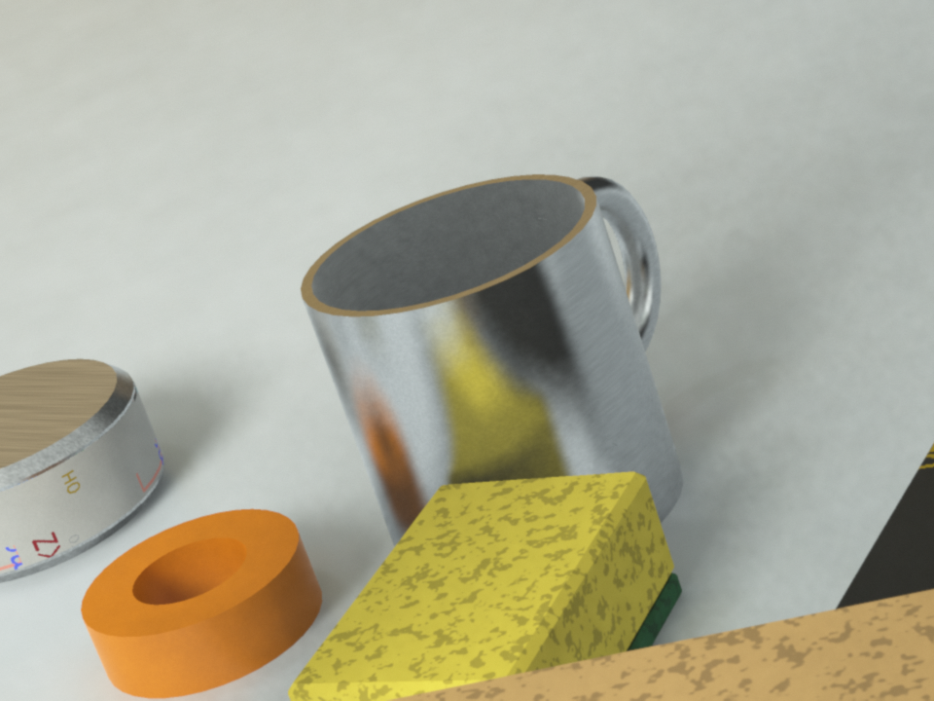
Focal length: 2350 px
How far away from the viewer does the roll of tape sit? Roughly 59.1cm.
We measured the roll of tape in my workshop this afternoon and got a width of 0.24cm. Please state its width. I think there's been a mix-up: it looks like 5.9cm, not 0.24cm.
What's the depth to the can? It's 68.2cm away.
